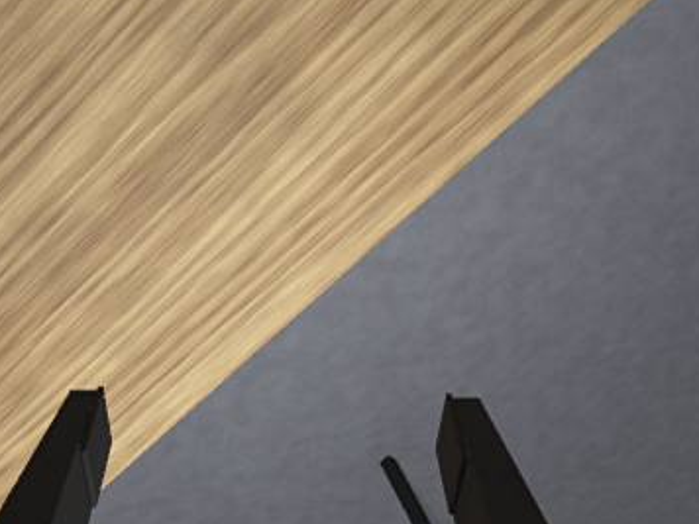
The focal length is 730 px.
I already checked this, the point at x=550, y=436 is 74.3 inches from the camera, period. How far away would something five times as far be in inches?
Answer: Going by the figure you gave, it's 371.5 inches.
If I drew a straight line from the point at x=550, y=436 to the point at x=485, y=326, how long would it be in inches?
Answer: 21 inches
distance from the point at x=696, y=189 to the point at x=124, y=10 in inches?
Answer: It comes to 59.1 inches.
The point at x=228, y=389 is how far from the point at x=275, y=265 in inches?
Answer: Straight line: 43.1 inches.
